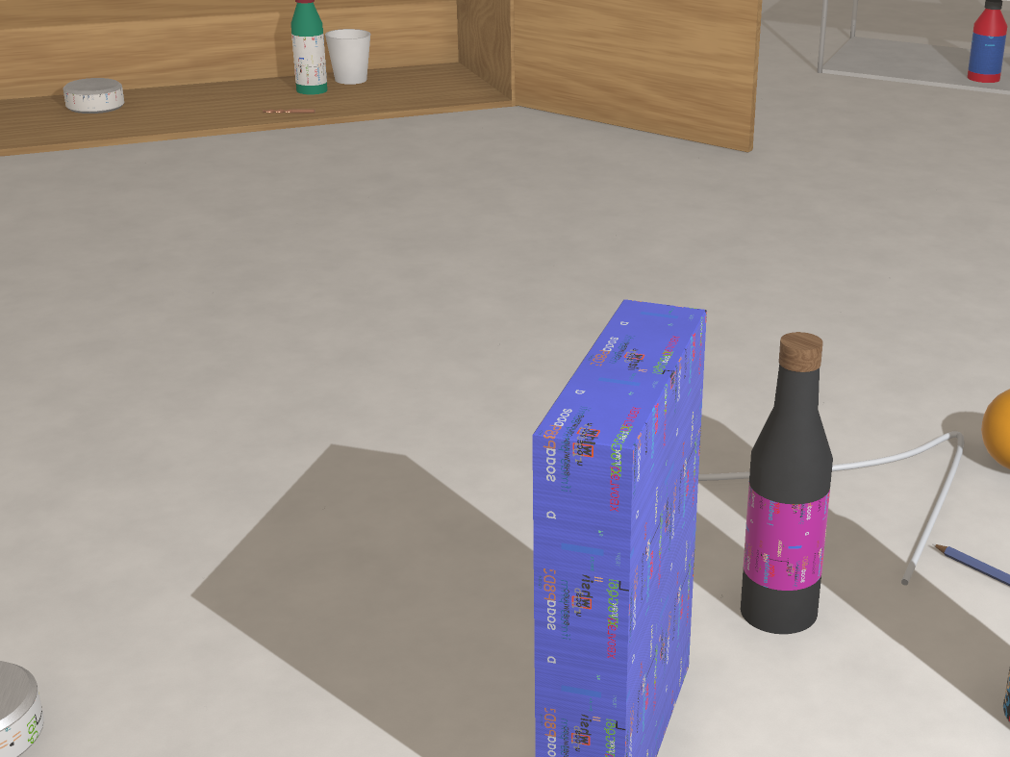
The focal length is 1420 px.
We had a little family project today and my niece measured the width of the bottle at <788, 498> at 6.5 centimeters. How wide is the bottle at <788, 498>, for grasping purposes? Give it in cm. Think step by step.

Actual size = 6.5 cm (as stated)
There's nothing to calculate: the width is 6.5 cm.
